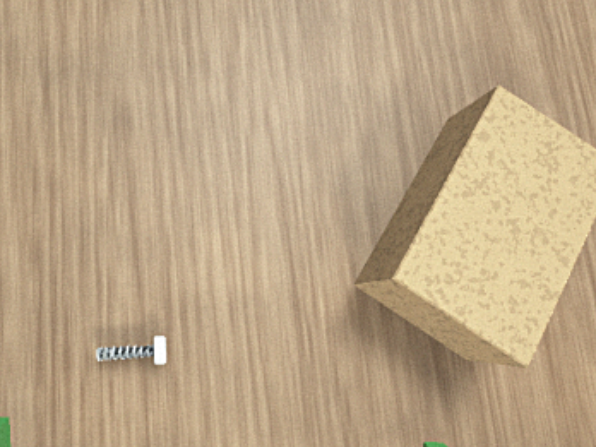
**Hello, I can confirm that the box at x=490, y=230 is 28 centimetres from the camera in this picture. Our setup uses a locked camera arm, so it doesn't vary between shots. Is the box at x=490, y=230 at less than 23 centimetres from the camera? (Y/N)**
N

